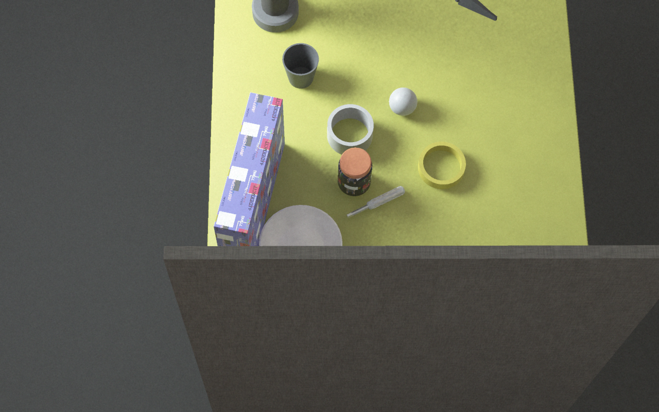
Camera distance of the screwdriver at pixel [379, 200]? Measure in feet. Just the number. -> 8
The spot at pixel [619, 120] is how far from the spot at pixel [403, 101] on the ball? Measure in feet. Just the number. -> 4
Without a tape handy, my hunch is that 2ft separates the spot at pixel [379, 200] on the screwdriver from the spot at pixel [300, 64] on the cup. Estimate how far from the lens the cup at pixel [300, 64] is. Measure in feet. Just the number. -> 8
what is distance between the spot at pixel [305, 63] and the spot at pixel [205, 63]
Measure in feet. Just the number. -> 4
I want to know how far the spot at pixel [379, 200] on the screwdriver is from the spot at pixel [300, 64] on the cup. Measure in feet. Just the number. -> 1
